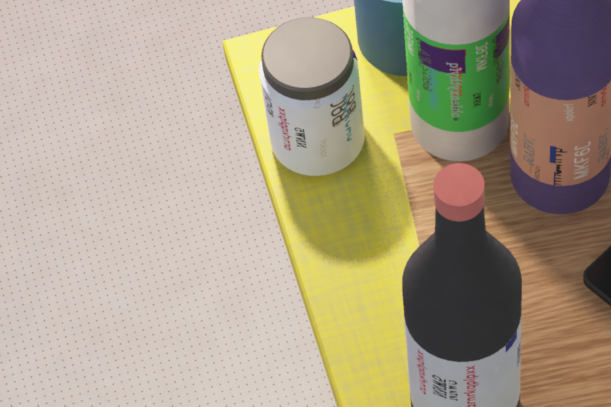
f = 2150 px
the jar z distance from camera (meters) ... 1.54
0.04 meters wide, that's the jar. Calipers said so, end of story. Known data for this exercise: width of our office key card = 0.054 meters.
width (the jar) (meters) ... 0.04
